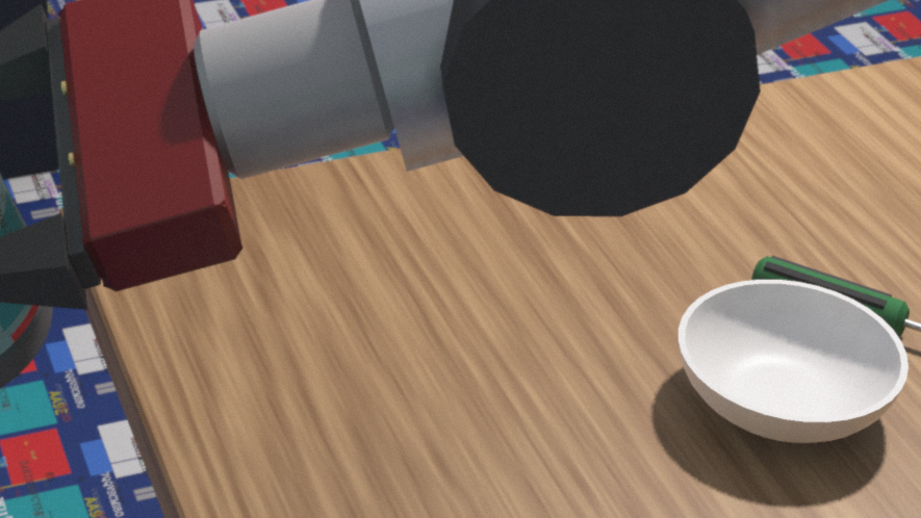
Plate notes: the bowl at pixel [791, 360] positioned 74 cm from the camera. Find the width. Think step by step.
Depth ≈ 74.0 cm, as given
Opposite edges: (679, 333), (900, 389)
Size in the image = √((900 - 679)² + (389 - 333)²) = 228 px
Focal length ≈ 1940 px
True size = depth × size in the image / focal length = 74.0 × 228 / 1940 = 8.7 cm
